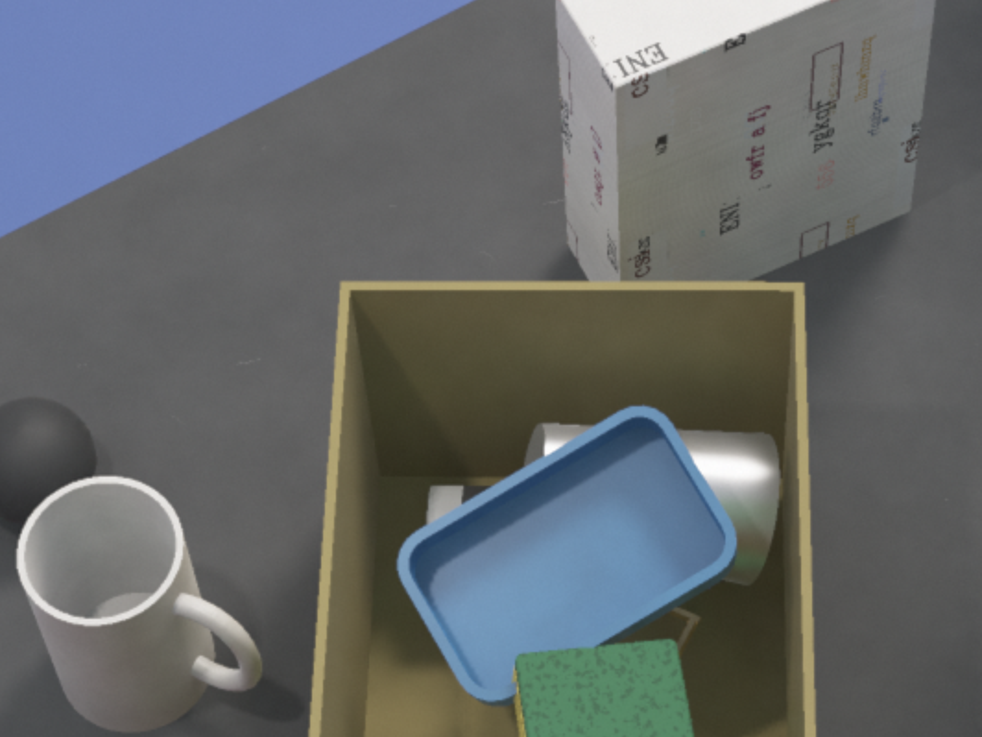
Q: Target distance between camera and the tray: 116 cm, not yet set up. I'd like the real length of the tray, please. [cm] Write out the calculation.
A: Depth ~ 131.7 cm
Edge pixels: (434, 635), (702, 476)
Size in the image = sqrt((702 - 434)**2 + (635 - 476)**2) = 312 px
Focal length ~ 3090 px
Physical size = depth * size in the image / focal length = 131.7 * 312 / 3090 = 13.3 cm
